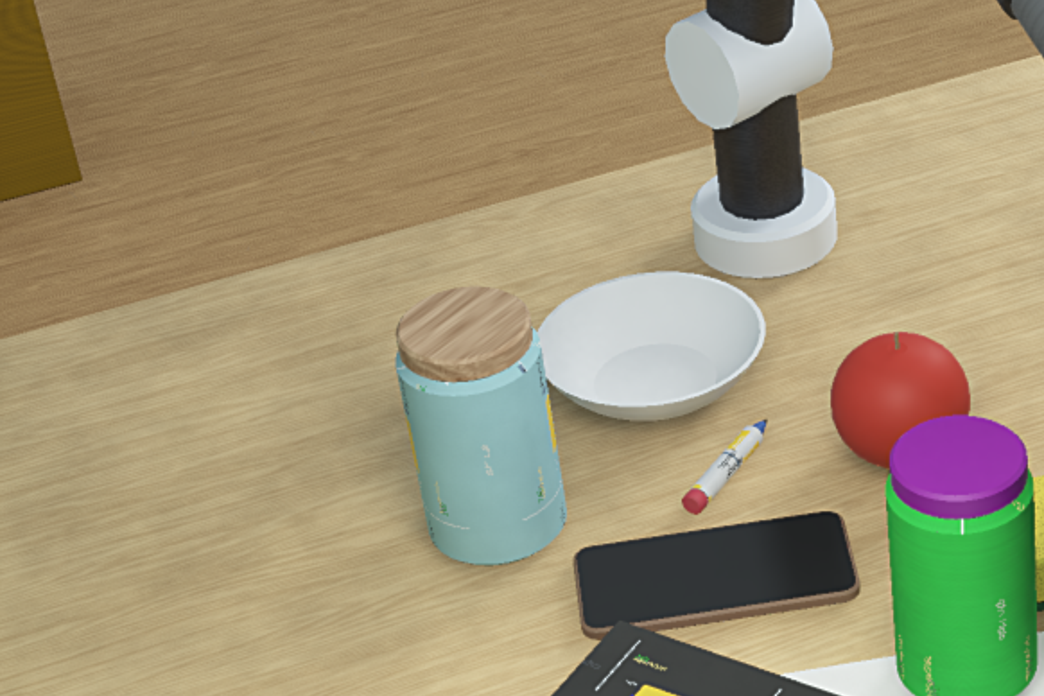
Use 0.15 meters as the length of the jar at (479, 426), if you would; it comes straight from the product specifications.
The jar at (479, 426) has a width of 0.07 meters.
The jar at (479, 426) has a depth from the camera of 1.35 meters.
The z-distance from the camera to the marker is 1.45 meters.
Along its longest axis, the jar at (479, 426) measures 0.15 meters.
